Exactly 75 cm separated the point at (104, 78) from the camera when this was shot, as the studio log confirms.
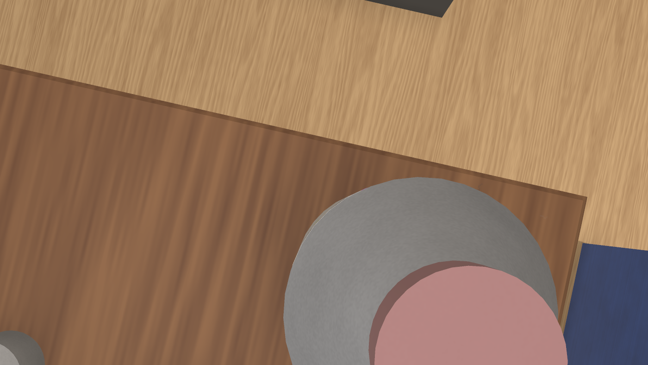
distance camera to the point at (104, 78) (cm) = 75
